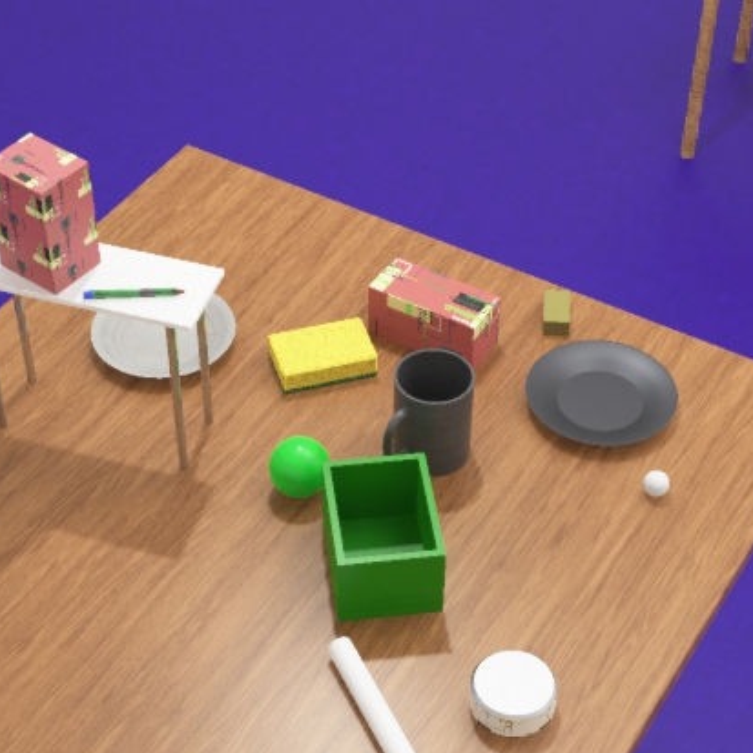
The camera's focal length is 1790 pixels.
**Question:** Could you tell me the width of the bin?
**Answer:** 0.11 meters

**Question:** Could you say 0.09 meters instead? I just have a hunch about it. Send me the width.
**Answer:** 0.11 meters

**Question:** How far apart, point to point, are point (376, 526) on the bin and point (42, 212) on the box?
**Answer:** 0.48 meters

